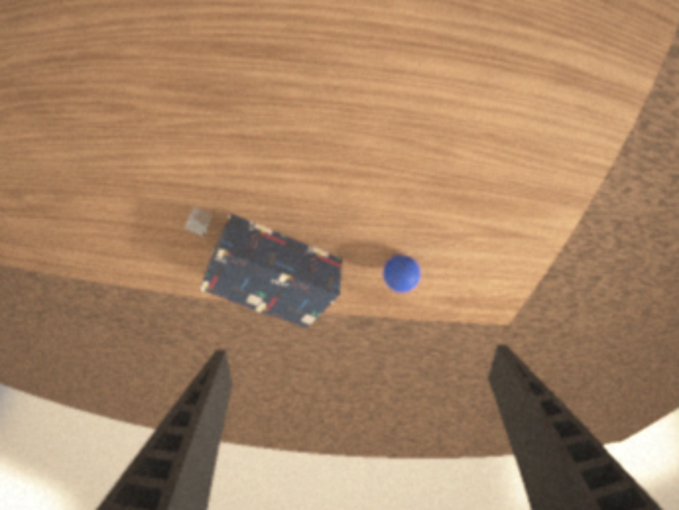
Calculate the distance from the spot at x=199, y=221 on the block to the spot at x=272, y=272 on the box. 0.089 m.
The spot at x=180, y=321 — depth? 2.274 m.
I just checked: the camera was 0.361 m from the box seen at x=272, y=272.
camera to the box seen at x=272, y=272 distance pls 0.361 m.
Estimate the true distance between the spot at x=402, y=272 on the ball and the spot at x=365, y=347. 1.828 m.
